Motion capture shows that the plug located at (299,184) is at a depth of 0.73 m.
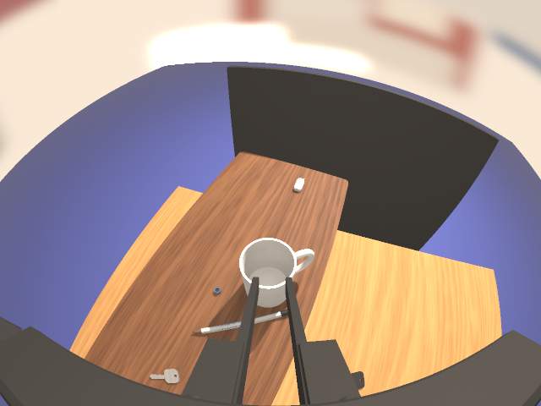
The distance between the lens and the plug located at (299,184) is 0.73 m.
